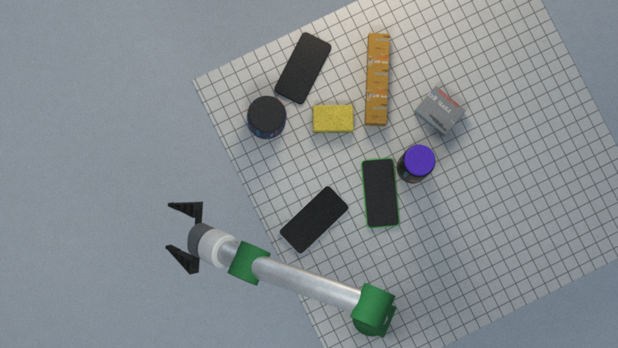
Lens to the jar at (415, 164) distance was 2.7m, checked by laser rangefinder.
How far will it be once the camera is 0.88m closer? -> 1.82m.
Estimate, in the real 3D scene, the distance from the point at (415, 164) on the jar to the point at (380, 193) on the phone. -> Approximately 0.15m.
